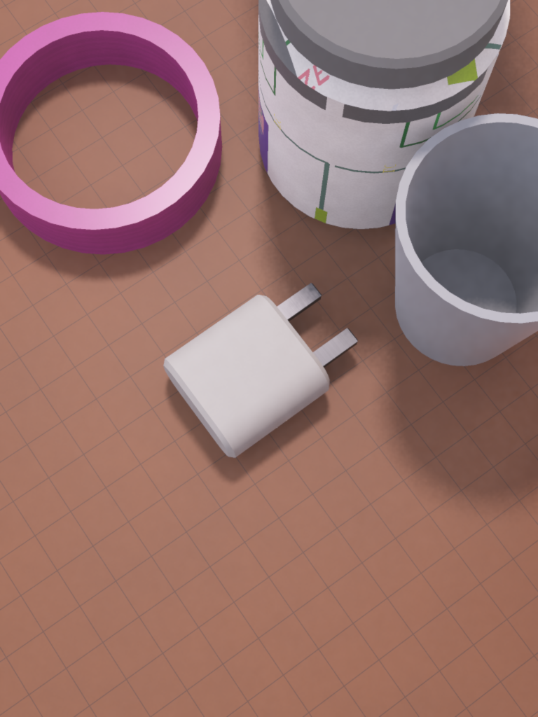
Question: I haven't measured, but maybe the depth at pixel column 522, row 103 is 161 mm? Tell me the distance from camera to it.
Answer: 418 mm

